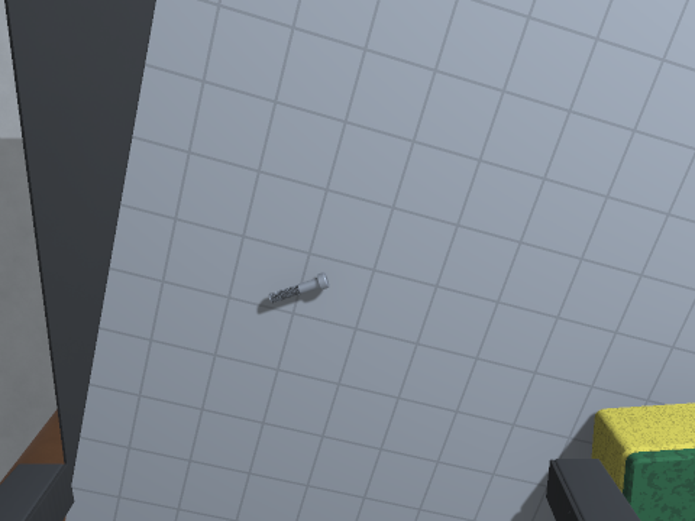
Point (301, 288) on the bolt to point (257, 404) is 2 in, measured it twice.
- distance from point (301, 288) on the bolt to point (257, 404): 2 in
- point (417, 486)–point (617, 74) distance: 7 in
